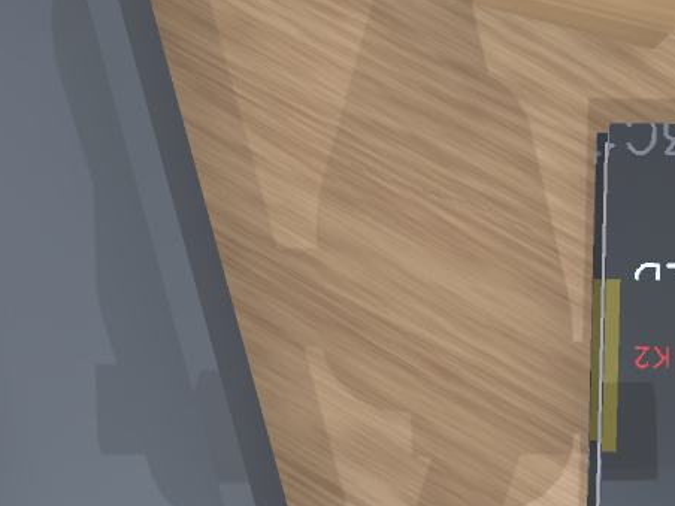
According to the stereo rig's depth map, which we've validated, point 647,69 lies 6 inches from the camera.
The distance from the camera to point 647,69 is 6 inches.
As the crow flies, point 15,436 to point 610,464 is 4 inches.
